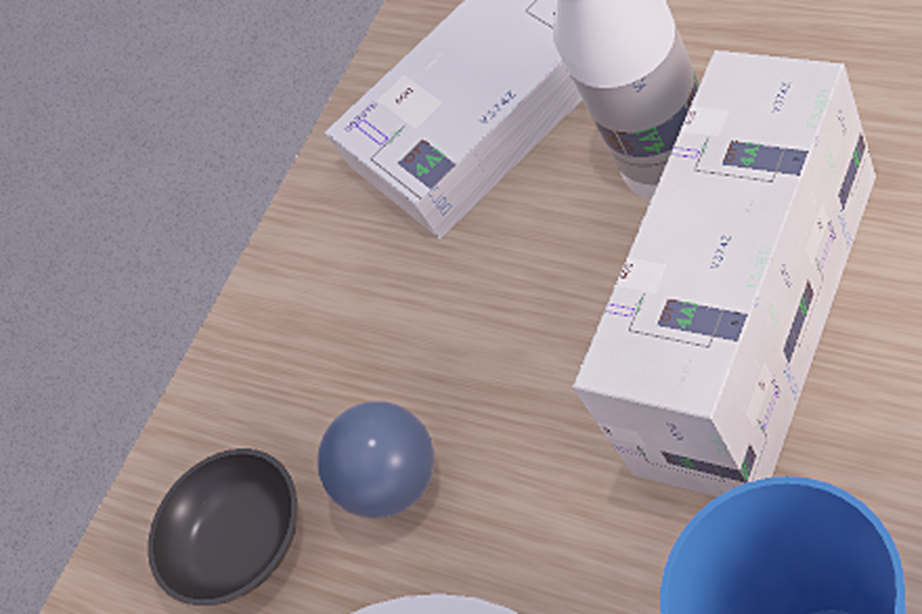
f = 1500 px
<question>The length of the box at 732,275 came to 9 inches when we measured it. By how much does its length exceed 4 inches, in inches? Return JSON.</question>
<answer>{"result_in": 5}</answer>
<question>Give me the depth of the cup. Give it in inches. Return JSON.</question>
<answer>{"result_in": 27.7}</answer>
